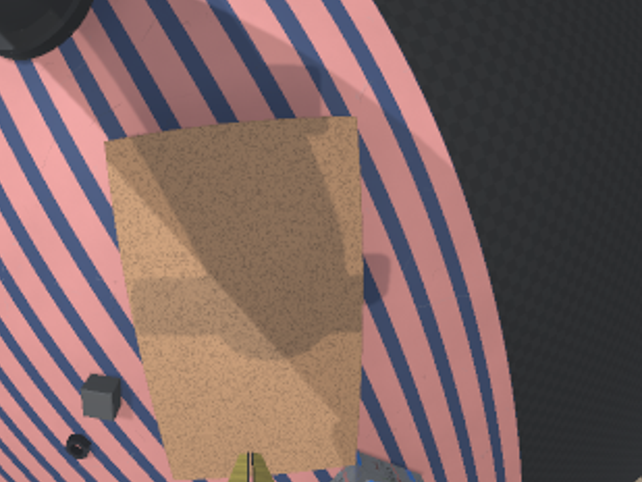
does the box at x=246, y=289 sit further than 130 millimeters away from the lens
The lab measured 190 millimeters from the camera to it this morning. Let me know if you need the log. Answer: yes
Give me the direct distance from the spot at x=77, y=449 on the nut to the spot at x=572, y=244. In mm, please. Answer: about 1376 millimeters
